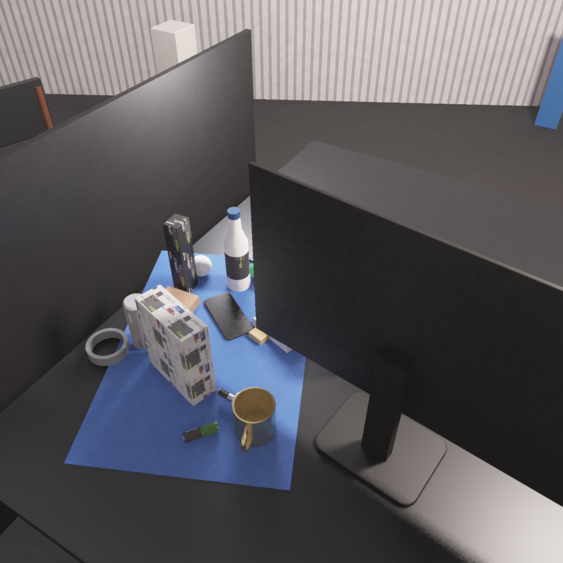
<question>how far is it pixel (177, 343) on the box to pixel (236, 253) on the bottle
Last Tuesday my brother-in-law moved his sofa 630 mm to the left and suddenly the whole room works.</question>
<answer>356 mm</answer>
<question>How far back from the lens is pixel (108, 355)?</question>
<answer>1224 mm</answer>
